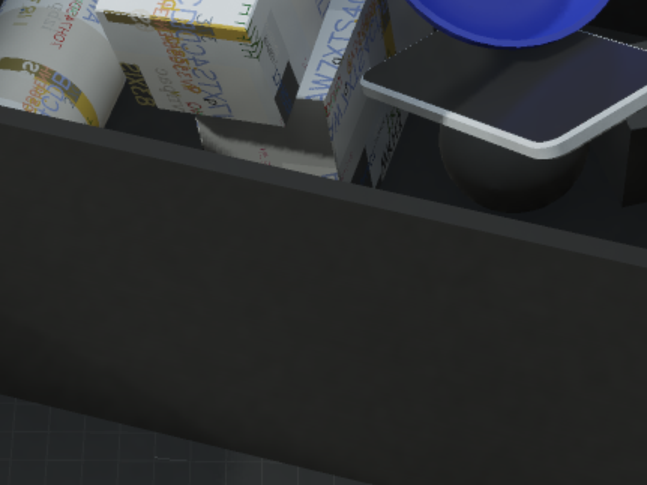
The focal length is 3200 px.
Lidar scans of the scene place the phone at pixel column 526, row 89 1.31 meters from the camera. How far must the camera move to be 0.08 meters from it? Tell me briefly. That would be 1.23 meters.
